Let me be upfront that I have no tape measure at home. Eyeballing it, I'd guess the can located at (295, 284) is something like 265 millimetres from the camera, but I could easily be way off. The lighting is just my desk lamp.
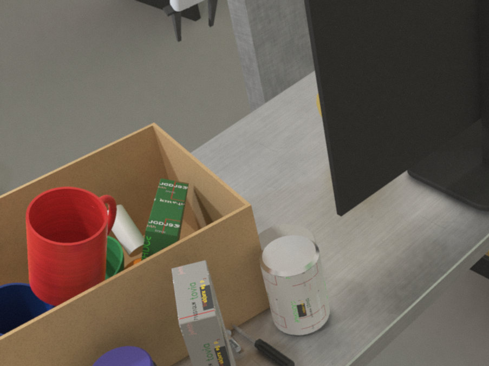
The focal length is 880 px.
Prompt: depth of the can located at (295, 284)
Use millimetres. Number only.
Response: 1051

